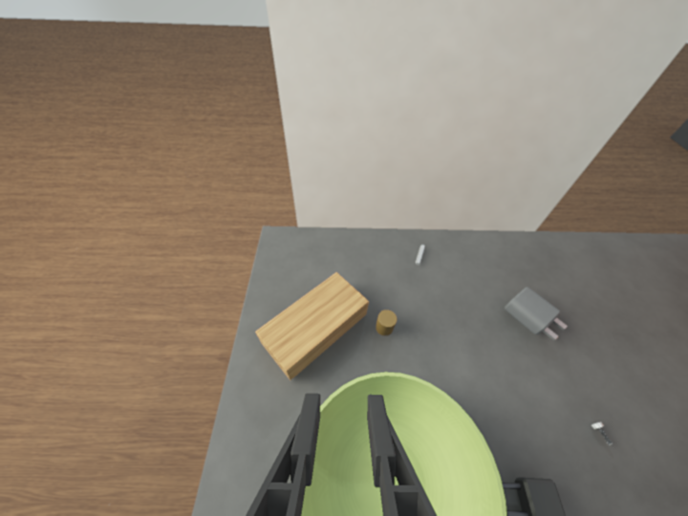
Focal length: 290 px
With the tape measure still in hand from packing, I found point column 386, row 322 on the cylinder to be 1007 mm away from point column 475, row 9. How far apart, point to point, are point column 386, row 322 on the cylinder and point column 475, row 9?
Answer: 1007 mm
